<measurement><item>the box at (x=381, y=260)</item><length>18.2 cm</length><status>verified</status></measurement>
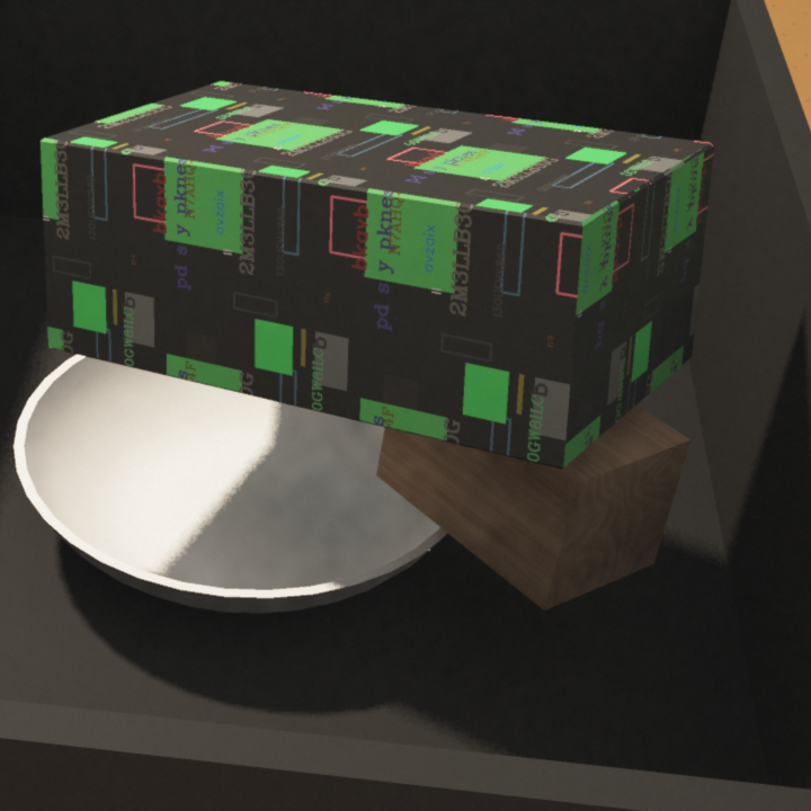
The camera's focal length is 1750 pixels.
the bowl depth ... 57 cm
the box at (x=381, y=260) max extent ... 18.2 cm
